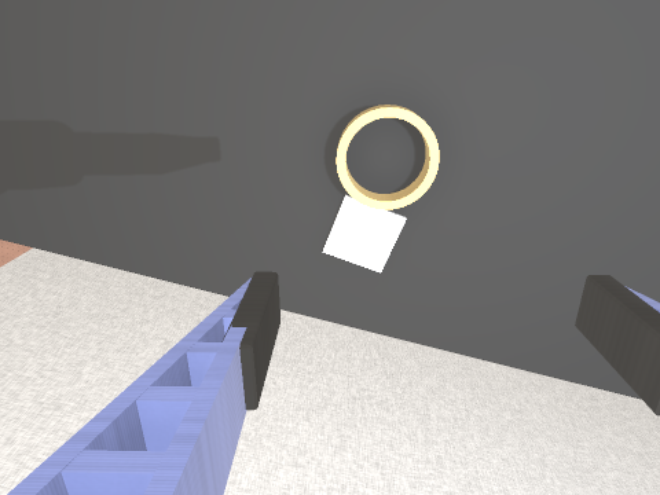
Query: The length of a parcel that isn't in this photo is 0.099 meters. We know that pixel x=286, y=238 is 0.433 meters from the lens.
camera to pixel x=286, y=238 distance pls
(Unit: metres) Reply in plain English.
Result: 0.433 meters from the camera.
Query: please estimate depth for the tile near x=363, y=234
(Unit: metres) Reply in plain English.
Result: The camera is 0.423 meters from the tile near x=363, y=234.
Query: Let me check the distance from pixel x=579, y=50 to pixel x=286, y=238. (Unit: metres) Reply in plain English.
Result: Straight line: 0.306 meters.
